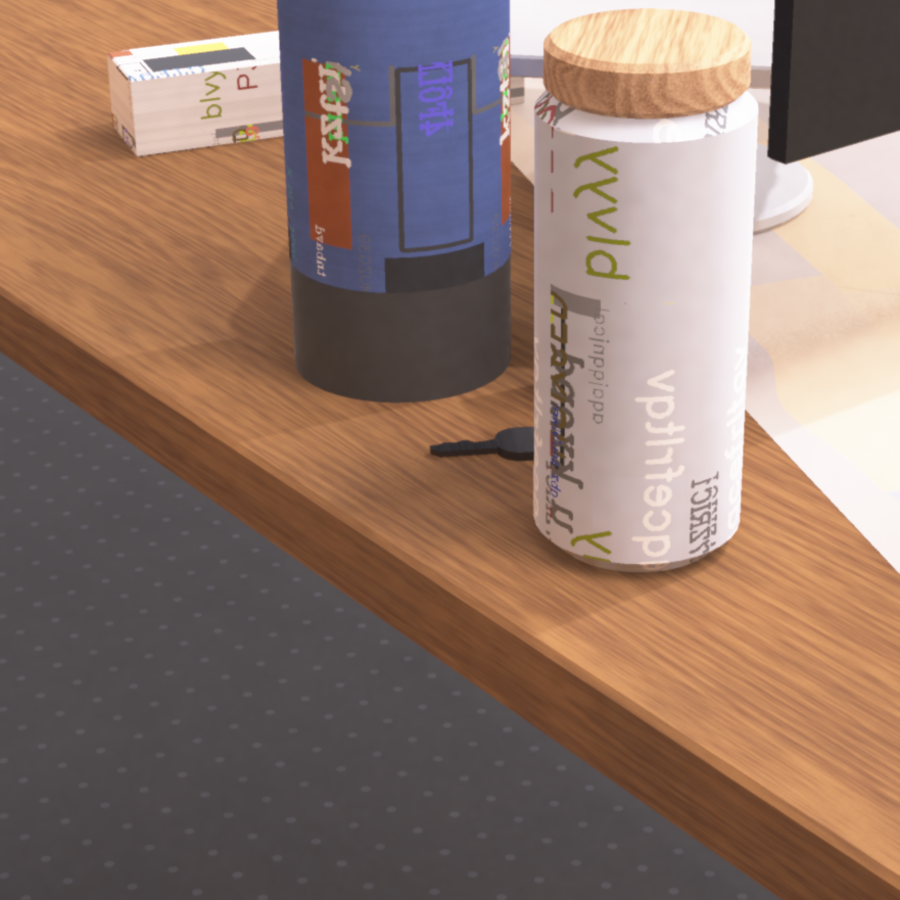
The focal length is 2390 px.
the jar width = 2.4 inches.
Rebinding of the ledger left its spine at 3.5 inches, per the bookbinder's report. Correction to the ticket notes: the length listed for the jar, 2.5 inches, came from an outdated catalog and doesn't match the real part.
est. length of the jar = 6.3 inches.
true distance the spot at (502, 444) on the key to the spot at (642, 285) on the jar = 5.1 inches.
